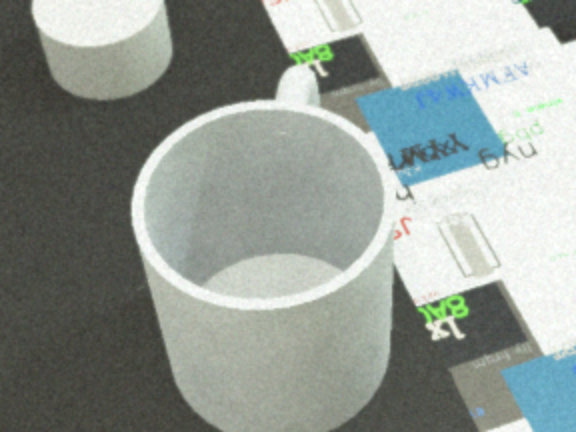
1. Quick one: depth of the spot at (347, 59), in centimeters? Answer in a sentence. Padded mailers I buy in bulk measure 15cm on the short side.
The spot at (347, 59) is at a depth of 44.7 cm.
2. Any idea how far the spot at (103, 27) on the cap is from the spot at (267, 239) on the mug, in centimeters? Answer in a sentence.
Going straight from the spot at (103, 27) on the cap to the spot at (267, 239) on the mug covers 10.6 cm.
